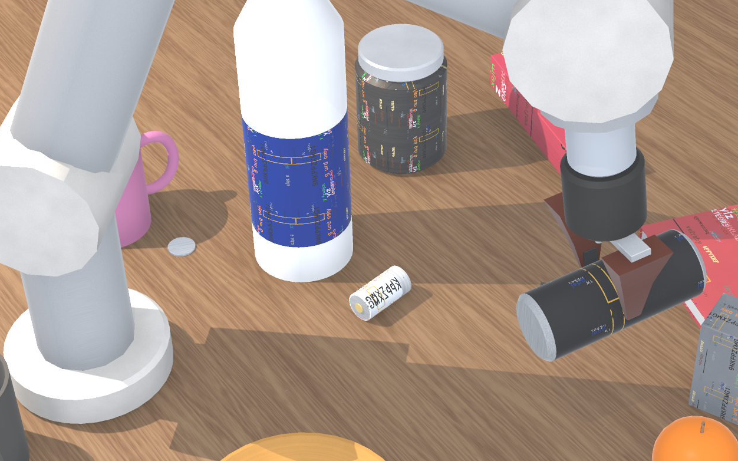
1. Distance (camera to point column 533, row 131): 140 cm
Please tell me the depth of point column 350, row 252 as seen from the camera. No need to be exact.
The depth is 128 cm.
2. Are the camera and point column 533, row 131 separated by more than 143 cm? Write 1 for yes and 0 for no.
0
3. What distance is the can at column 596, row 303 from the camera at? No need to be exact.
103 cm.
